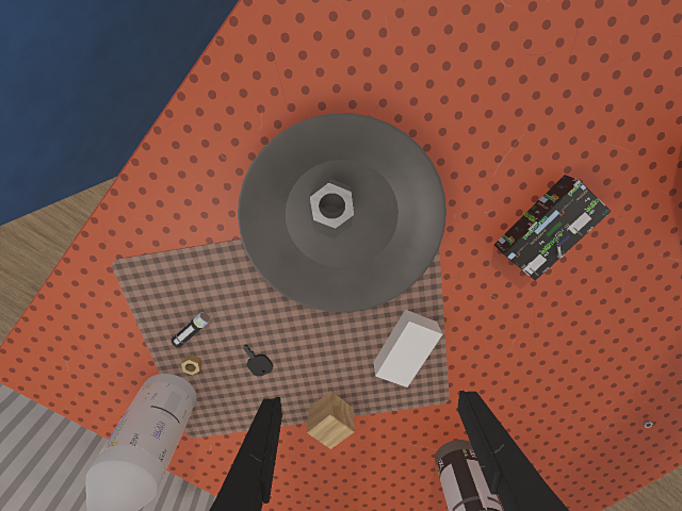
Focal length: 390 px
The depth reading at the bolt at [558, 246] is 377 millimetres.
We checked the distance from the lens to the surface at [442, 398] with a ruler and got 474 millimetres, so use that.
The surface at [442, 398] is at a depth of 474 millimetres.
